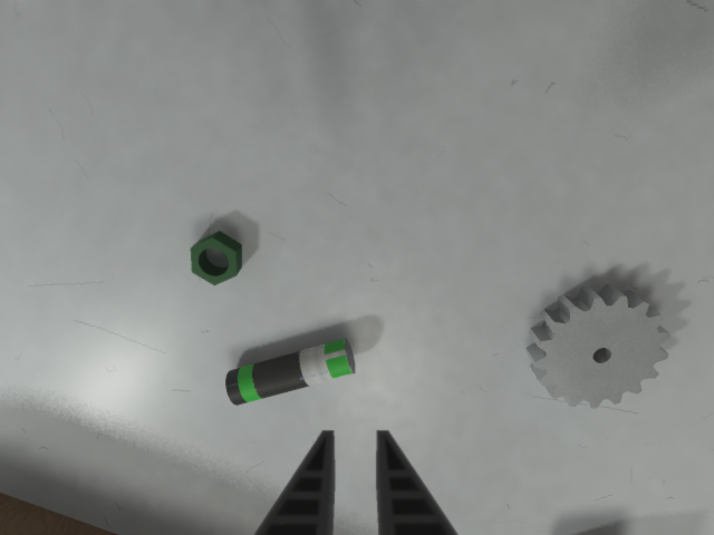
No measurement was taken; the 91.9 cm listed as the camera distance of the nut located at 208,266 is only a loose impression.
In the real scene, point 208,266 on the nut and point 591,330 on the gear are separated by 14.4 cm, point to point.
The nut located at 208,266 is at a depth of 16.2 cm.
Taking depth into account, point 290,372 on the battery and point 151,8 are 13 cm apart.
